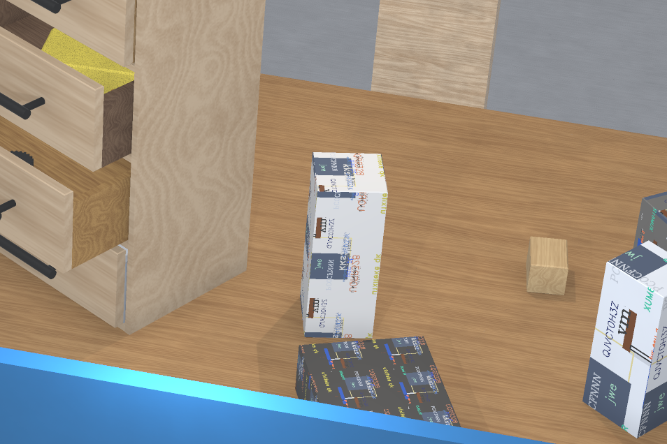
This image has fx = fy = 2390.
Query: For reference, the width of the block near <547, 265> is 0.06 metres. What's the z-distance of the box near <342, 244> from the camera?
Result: approximately 3.3 metres
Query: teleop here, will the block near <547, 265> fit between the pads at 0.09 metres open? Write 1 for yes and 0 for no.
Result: 1
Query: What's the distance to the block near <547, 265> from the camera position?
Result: approximately 3.49 metres
